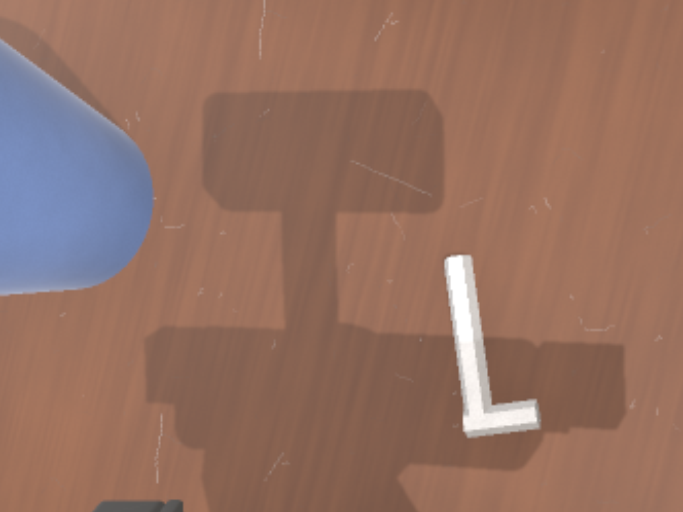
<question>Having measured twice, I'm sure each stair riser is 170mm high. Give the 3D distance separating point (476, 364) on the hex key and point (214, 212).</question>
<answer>about 108mm</answer>
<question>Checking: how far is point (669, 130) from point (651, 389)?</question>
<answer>about 79mm</answer>
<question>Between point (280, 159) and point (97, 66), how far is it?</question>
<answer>about 82mm</answer>
